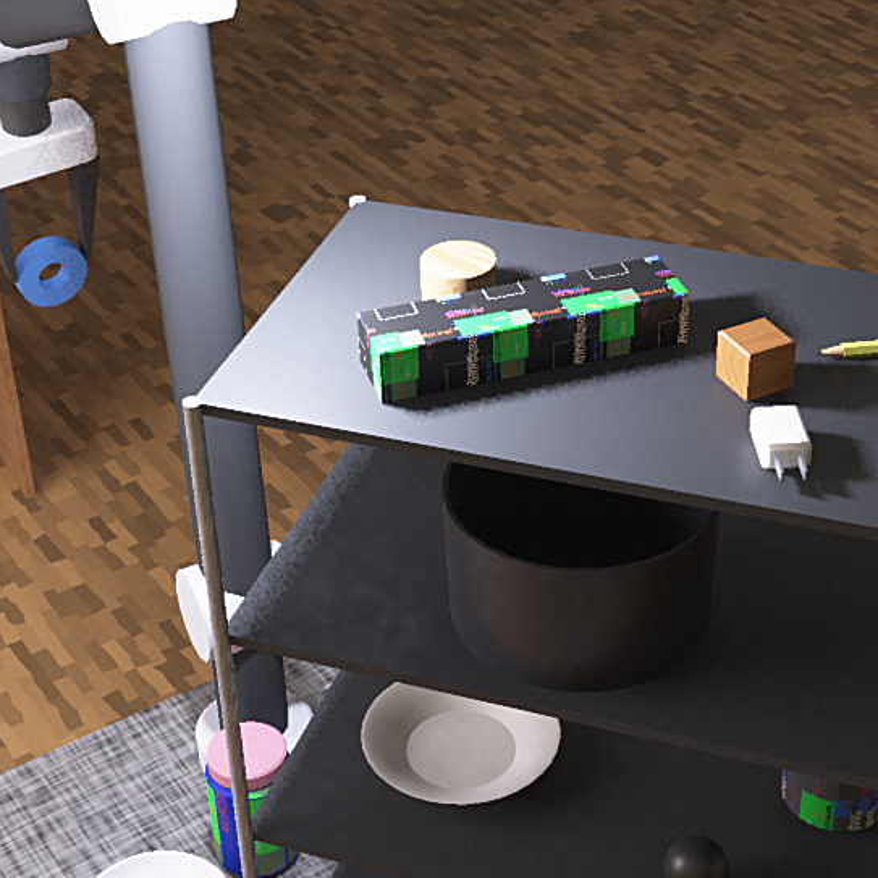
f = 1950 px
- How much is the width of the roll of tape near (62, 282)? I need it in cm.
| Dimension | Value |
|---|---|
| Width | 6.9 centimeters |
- 6.9 cm
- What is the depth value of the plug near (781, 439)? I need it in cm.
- 104.2 cm
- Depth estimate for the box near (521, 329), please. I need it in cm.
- 111.6 cm
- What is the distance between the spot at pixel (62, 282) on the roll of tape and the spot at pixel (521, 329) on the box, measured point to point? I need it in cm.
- 90.6 cm
